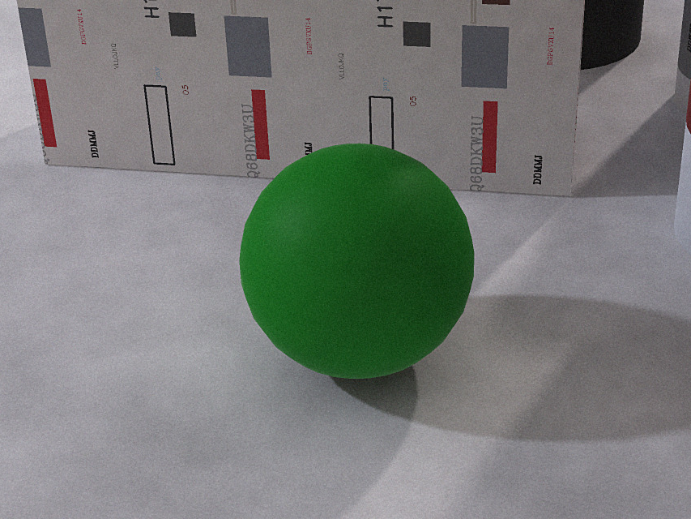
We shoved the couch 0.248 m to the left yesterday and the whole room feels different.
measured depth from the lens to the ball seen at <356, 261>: 0.35 m
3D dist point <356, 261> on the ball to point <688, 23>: 0.224 m
